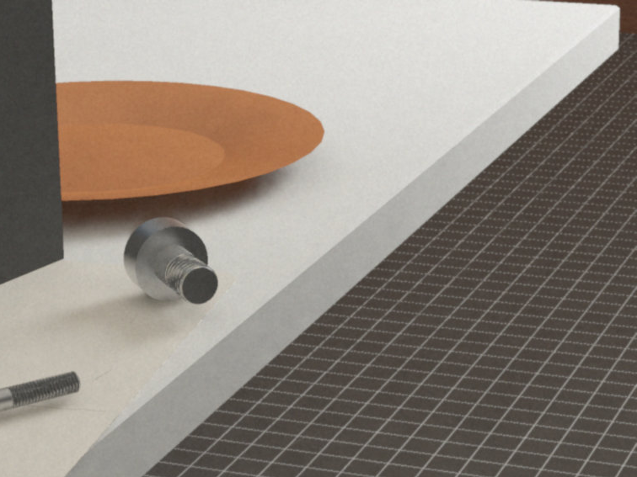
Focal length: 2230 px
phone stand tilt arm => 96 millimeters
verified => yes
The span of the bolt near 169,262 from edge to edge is 30 millimeters.
